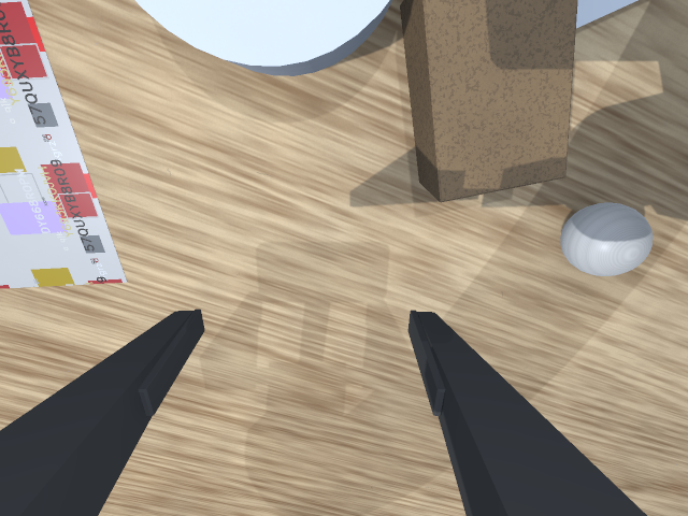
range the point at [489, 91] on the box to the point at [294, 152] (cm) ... 9.8
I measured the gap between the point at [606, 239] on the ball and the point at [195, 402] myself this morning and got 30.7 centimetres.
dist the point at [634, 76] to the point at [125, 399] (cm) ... 26.7
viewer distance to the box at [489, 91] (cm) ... 14.3
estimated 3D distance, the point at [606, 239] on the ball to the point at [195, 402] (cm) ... 30.7
